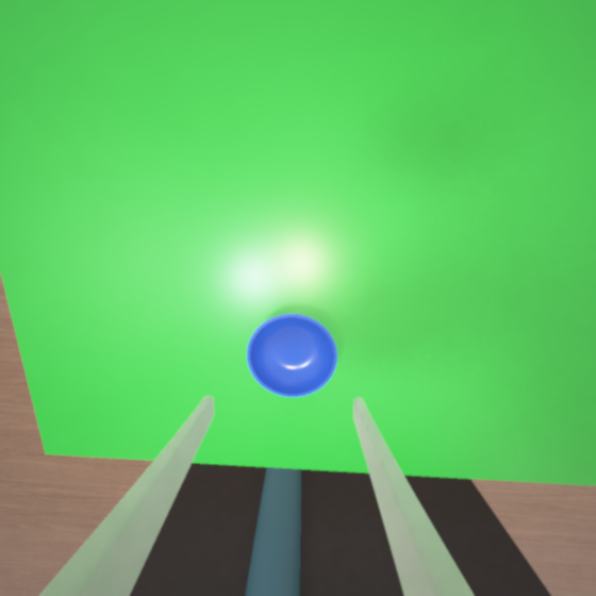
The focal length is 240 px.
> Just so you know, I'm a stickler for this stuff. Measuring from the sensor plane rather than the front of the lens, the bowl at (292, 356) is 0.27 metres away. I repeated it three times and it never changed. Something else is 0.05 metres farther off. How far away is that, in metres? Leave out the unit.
0.32
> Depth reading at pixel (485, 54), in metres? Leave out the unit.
0.205
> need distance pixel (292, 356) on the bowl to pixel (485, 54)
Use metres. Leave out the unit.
0.323
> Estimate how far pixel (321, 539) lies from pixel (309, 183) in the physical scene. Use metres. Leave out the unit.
0.758
